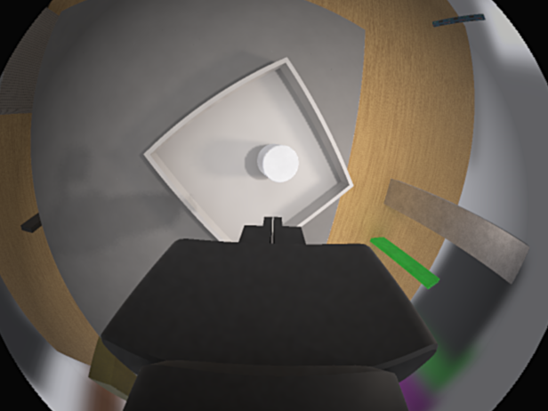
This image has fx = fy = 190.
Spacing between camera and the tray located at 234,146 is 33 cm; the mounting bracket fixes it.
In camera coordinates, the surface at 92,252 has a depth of 30 cm.
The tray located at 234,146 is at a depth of 33 cm.
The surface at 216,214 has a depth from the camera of 37 cm.
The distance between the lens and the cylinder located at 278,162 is 32 cm.
